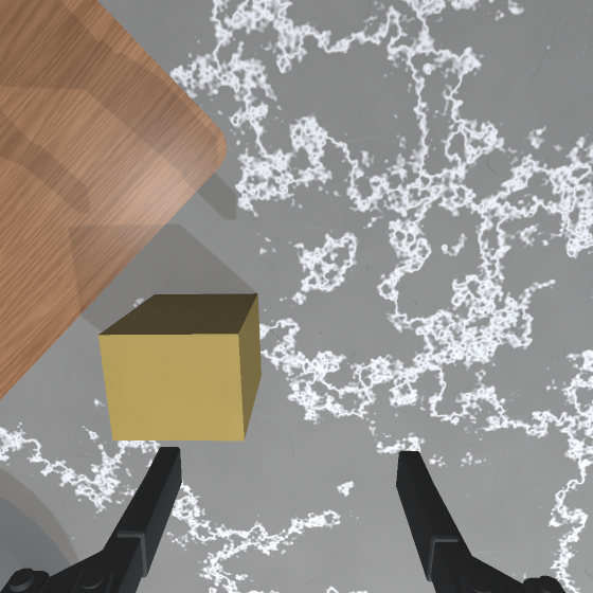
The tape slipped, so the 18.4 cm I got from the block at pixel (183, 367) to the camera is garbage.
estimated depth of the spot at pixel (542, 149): 24.8 cm
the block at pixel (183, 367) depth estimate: 20.8 cm
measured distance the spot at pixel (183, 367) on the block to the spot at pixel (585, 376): 24.6 cm
